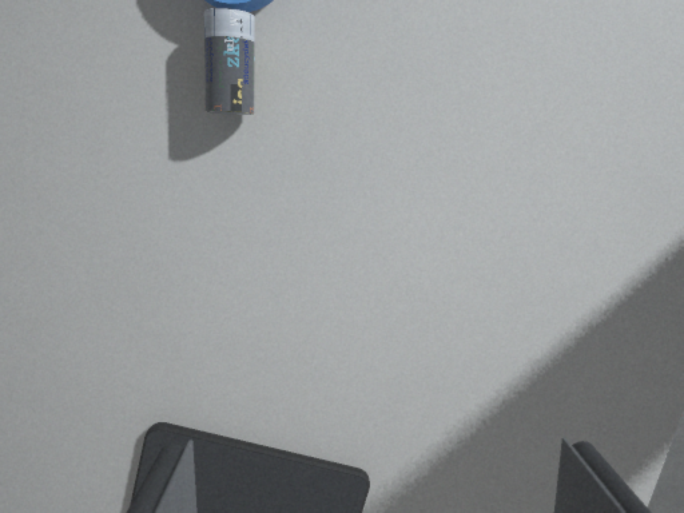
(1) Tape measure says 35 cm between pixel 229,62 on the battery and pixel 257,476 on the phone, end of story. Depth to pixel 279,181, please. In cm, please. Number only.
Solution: 42.1
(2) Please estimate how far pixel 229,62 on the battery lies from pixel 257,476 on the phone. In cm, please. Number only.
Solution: 35
